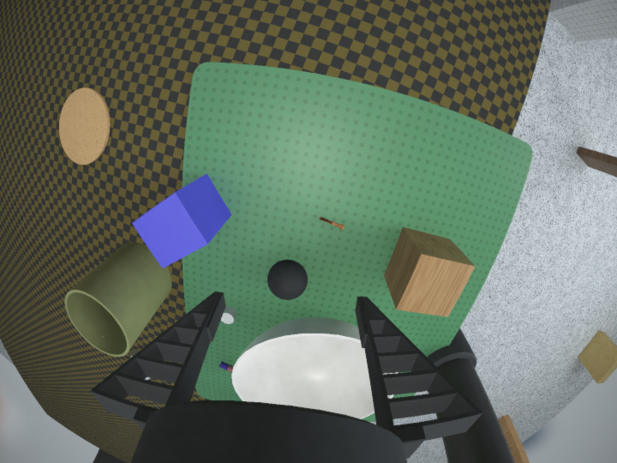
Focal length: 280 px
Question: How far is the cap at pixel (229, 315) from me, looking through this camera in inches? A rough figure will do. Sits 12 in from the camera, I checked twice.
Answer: 12 in

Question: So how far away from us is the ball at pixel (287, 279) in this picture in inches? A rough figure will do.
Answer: 10 in

